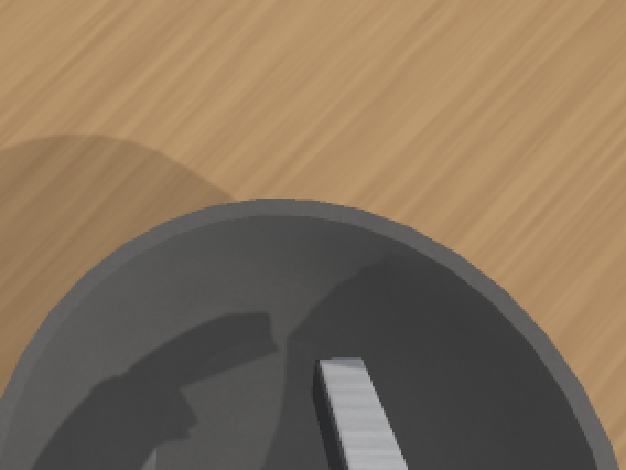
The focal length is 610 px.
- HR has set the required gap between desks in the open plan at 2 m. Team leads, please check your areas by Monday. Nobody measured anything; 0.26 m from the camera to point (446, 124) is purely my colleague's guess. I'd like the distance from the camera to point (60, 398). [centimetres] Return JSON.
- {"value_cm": 11.3}
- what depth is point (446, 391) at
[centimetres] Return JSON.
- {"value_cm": 13.2}
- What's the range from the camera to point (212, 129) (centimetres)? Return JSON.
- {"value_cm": 15.2}
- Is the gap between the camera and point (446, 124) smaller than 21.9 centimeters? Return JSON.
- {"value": true}
